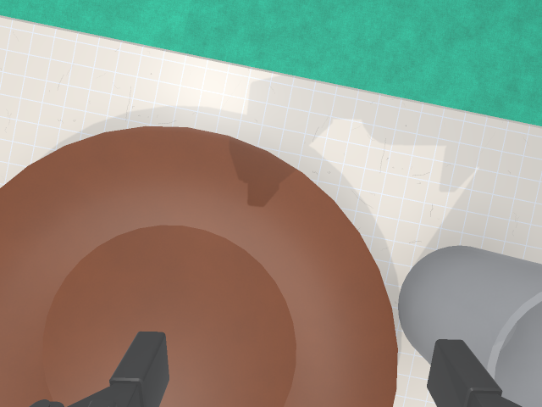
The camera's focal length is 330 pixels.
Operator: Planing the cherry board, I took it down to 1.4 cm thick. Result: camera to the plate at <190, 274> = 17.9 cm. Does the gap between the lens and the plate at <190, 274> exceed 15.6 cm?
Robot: Yes
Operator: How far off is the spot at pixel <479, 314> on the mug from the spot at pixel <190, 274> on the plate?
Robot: Roughly 13.3 cm
